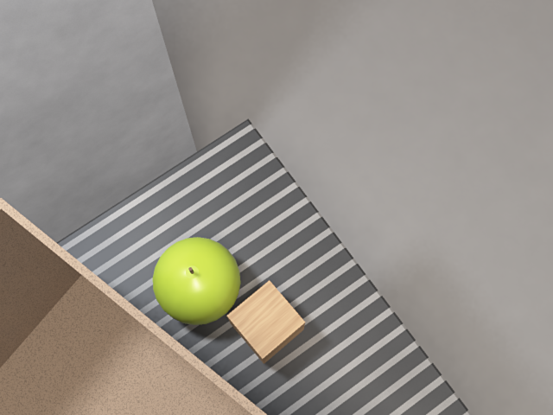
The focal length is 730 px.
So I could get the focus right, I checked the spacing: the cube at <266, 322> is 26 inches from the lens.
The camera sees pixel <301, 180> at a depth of 64.7 inches.
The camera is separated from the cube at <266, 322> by 26 inches.
